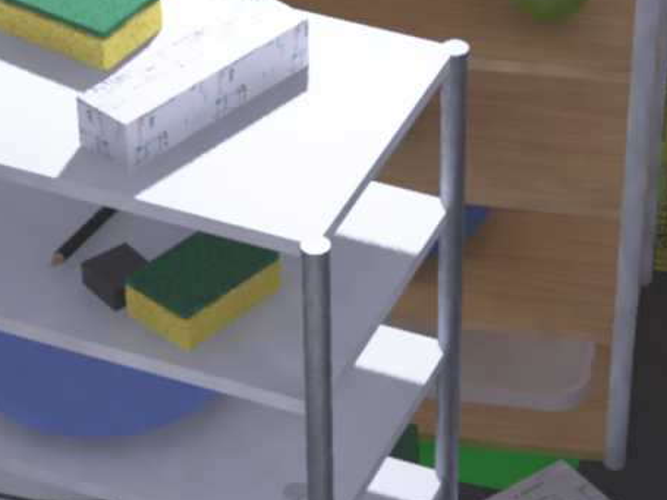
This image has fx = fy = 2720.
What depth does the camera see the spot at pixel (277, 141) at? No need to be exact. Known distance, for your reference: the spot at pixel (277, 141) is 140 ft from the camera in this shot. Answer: 140 ft can't be right. It looks like about 6 ft.
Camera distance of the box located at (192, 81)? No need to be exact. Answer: 6 ft.
